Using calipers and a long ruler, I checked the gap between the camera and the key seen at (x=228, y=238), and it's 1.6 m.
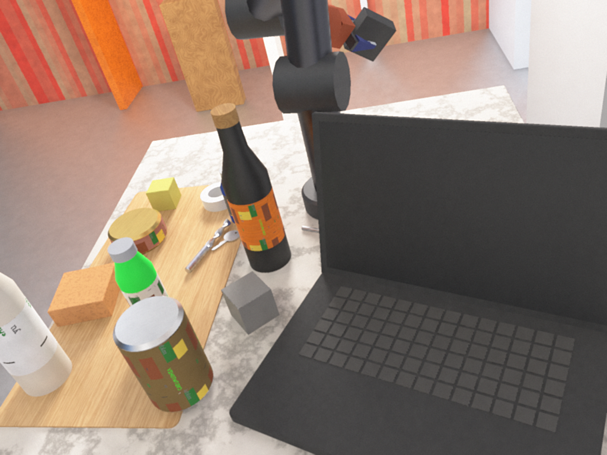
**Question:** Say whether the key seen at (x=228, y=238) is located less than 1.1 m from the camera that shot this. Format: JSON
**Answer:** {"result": false}

